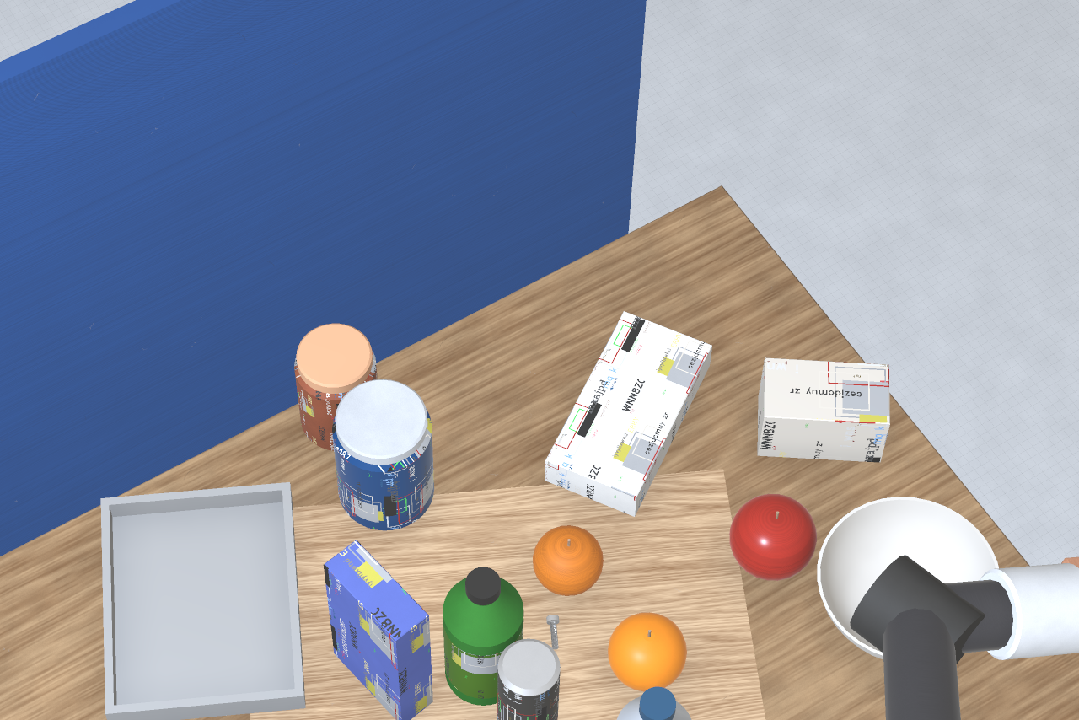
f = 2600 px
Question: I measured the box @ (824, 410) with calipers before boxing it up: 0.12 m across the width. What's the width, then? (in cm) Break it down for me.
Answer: Real span = 12.0 cm (your figure)
There's nothing to calculate: the width is 12.0 cm.
